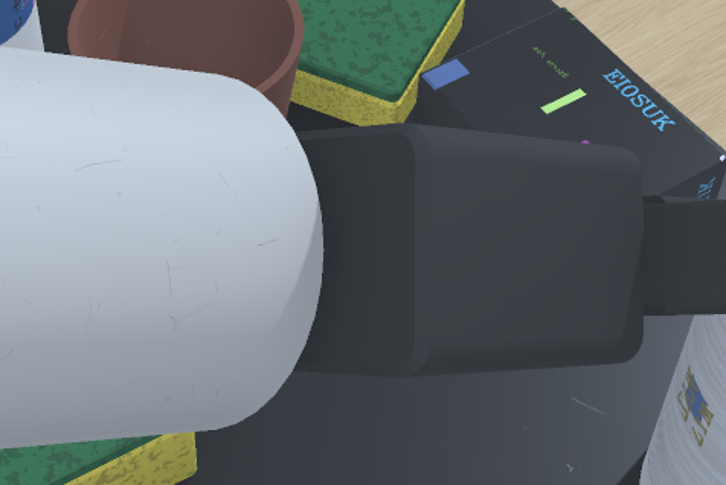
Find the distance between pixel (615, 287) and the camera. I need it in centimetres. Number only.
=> 20.6
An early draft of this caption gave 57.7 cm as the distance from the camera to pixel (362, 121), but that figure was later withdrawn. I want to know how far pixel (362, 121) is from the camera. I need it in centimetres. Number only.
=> 56.3
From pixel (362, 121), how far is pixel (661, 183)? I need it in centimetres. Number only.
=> 11.2
